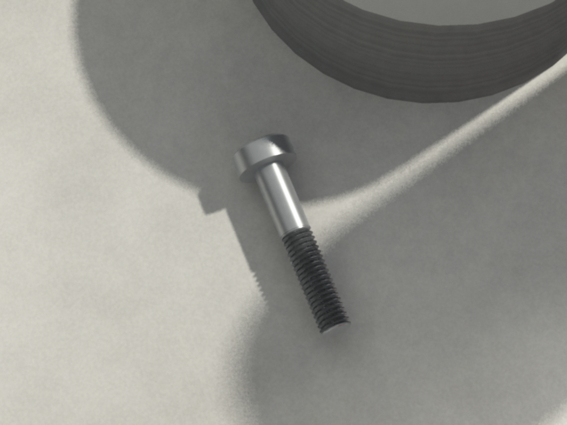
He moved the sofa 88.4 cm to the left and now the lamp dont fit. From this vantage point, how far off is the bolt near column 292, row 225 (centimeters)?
47.9 centimetres

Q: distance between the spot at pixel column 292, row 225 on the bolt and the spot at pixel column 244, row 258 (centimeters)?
1.7 centimetres

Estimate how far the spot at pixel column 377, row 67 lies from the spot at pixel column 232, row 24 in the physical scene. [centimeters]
4.4 centimetres

